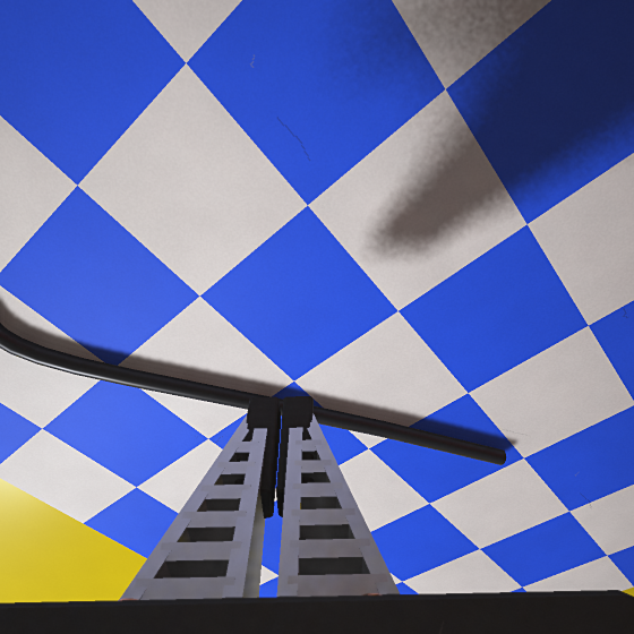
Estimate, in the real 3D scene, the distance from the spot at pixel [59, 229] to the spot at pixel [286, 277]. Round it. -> About 7 centimetres.
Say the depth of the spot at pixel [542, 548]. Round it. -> About 22 centimetres.
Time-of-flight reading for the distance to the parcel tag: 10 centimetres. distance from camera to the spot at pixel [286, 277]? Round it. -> About 14 centimetres.
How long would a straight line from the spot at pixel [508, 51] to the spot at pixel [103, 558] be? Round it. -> About 28 centimetres.
